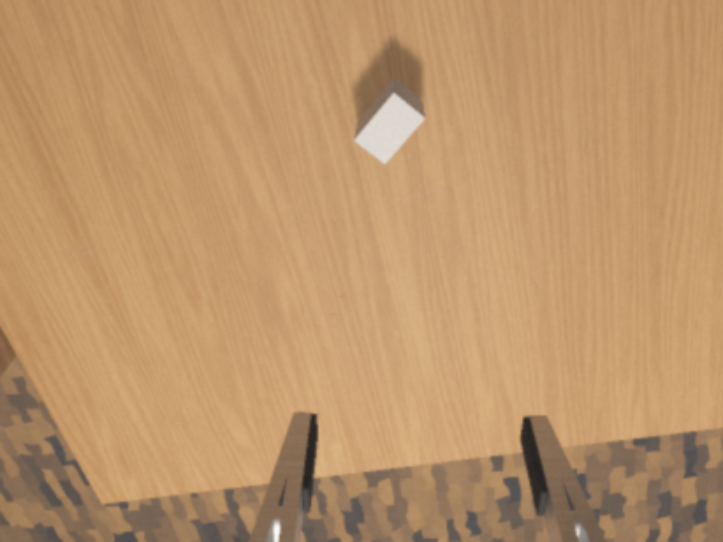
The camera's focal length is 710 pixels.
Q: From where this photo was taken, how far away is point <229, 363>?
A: Its depth is about 20.2 inches.
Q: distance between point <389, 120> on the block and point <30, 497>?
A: About 56.2 inches.
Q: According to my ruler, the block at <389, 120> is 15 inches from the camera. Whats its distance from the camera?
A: That's 15 inches.
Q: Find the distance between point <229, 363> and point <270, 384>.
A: Straight line: 1.3 inches.
